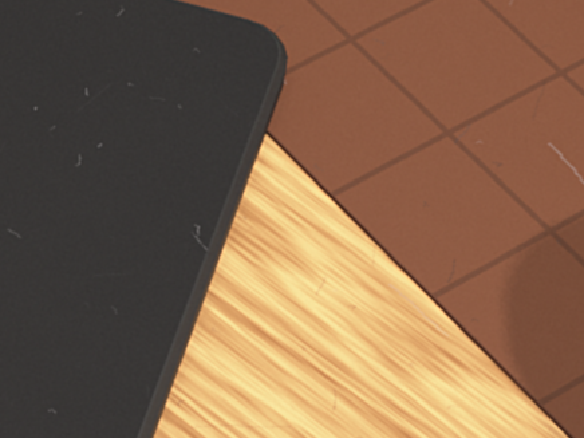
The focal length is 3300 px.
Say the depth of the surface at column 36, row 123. 63.9 centimetres.
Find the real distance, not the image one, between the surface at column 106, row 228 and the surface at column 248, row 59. 5.4 centimetres.
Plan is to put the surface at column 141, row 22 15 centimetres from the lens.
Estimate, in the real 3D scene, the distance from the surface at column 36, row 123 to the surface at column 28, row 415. 7.1 centimetres.
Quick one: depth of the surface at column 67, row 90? 64.6 centimetres.
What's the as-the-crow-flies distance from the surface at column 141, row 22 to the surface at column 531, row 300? 9.7 centimetres.
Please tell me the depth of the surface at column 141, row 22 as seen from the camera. 66.1 centimetres.
